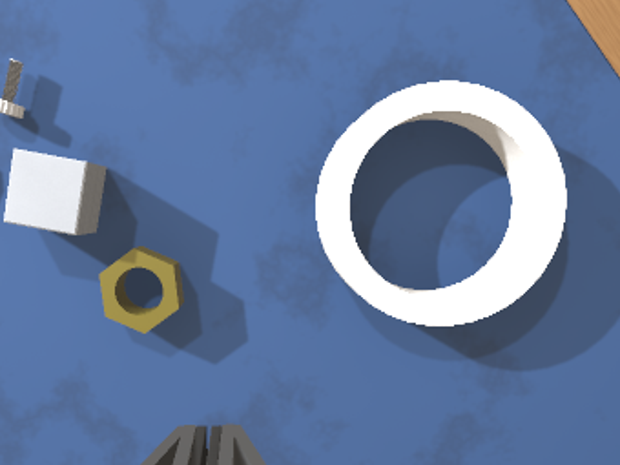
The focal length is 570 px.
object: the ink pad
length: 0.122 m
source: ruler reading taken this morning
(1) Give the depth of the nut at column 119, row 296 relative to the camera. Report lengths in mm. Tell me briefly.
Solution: About 242 mm.
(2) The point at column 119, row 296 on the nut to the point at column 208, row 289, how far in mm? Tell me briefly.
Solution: Approximately 40 mm.
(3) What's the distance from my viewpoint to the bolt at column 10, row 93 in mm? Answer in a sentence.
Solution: I'd estimate 237 mm.
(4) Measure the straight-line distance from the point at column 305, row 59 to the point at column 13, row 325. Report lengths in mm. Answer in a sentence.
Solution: It comes to 178 mm.
